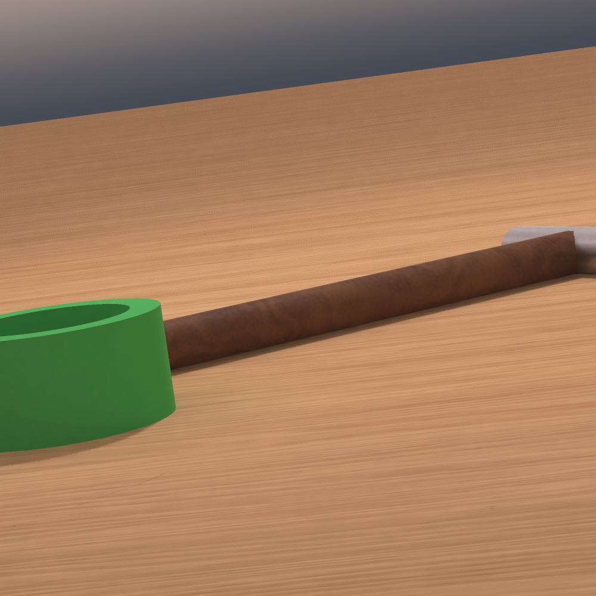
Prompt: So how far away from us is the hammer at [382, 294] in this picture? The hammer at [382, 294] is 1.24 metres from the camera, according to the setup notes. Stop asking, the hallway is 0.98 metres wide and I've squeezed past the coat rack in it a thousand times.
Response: 1.24 metres

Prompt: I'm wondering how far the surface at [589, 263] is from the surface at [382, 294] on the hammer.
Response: 0.15 metres

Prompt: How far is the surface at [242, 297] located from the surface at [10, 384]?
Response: 0.47 metres

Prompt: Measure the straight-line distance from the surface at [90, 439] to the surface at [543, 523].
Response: 0.33 metres

